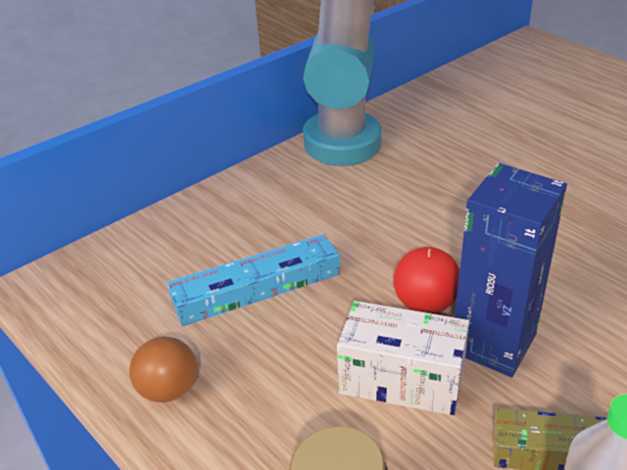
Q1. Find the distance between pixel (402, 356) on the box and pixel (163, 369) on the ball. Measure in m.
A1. 0.235m

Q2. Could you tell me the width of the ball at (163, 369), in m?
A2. 0.064m

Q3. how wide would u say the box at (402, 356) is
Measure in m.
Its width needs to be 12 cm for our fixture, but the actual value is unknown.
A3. 0.125m

